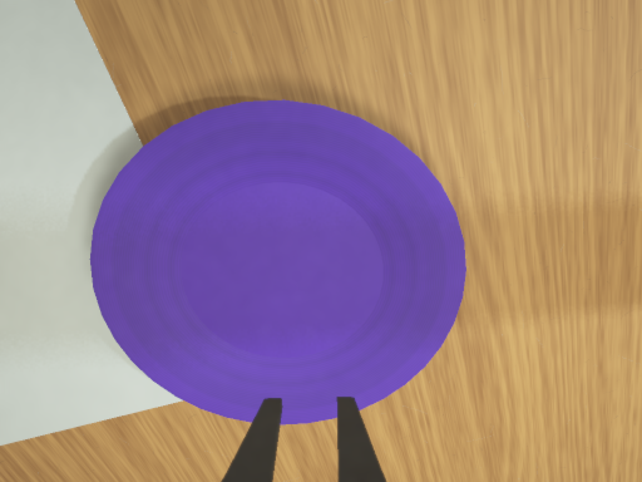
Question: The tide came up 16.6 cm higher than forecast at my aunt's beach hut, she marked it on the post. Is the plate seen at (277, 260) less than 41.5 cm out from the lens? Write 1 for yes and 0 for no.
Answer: 1

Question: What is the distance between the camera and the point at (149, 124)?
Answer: 26.1 cm

